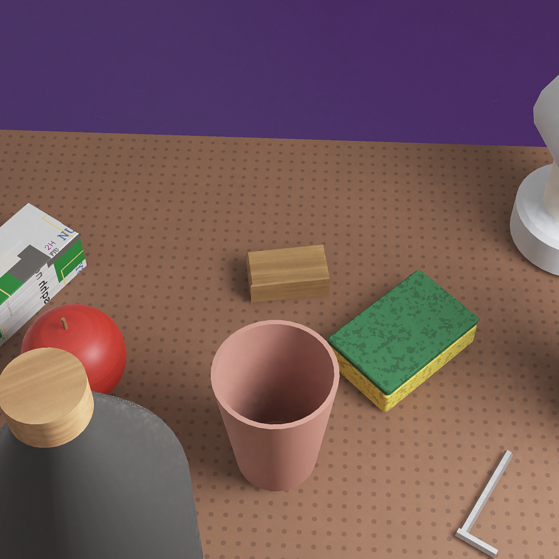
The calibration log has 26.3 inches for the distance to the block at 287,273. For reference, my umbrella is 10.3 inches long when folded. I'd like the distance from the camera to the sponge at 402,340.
24.8 inches from the camera.
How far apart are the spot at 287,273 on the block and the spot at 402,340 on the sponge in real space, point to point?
I get 3.5 inches.
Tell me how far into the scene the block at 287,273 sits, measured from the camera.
It's 26.3 inches, as stated.
